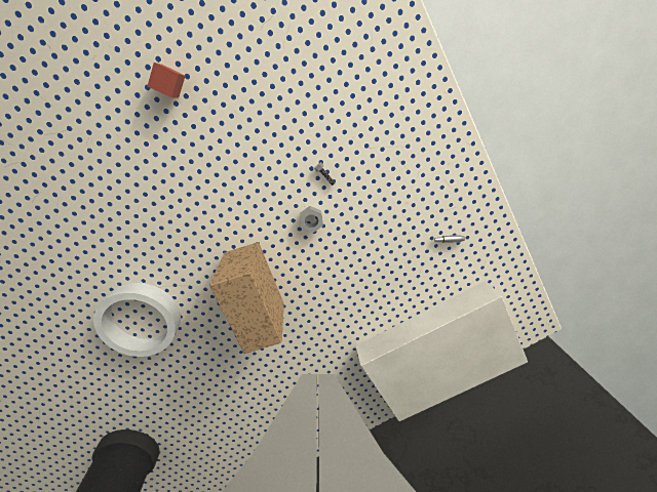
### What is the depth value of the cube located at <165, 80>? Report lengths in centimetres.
approximately 32.4 cm

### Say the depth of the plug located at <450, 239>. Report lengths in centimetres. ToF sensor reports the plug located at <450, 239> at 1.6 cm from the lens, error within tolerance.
I think there's been a mix-up: it looks like 43.1 cm, not 1.6 cm.

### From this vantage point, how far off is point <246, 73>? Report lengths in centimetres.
approximately 34.7 cm

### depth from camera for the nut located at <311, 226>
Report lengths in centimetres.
approximately 40.9 cm

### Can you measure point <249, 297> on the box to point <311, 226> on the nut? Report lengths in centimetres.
approximately 11.2 cm

